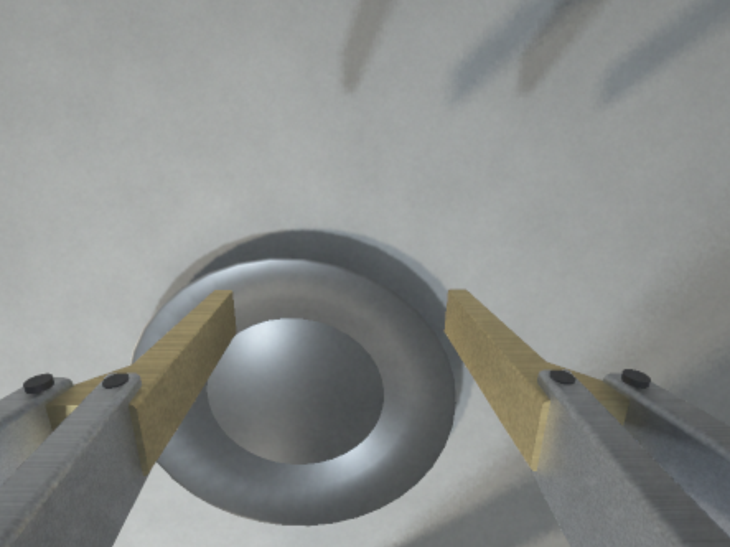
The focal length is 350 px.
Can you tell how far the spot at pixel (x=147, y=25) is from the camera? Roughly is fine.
19 cm.

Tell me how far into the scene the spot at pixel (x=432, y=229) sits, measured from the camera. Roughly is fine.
24 cm.

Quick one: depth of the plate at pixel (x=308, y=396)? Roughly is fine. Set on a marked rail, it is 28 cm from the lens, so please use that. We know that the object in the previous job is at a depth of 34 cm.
28 cm.

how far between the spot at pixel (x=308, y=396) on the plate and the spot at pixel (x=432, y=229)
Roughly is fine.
16 cm.

